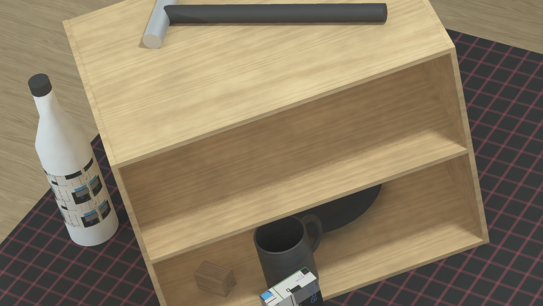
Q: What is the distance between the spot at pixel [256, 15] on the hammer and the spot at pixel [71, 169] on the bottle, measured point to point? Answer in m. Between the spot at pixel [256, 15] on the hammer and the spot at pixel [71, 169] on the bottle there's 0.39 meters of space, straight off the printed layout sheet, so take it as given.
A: 0.39 meters.
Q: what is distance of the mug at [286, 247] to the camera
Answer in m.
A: 2.71 meters.
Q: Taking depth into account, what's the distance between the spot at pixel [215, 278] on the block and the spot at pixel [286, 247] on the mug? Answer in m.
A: 0.11 meters.
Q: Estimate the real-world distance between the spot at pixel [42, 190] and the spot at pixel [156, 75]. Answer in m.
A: 1.87 meters.
